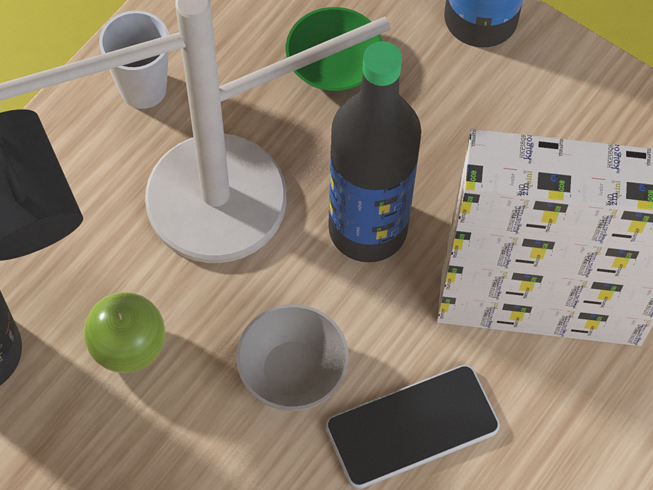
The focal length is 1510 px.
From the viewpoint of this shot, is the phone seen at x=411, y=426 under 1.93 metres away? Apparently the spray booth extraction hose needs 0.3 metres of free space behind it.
Yes.

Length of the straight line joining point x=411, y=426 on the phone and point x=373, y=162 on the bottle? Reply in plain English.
The distance from point x=411, y=426 on the phone to point x=373, y=162 on the bottle is 0.25 metres.

